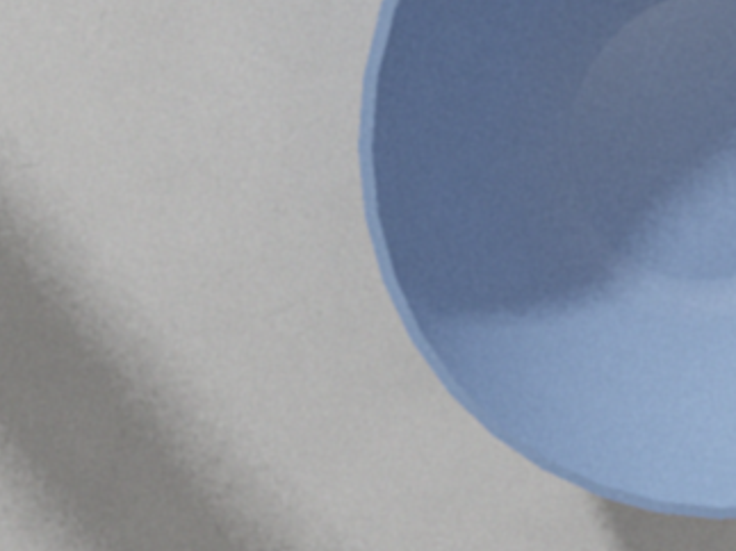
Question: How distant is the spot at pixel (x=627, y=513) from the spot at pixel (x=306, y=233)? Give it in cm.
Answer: Looks like 12.5 cm.

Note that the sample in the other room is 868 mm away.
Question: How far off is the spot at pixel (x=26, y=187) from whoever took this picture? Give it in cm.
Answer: 25.8 cm from the camera.

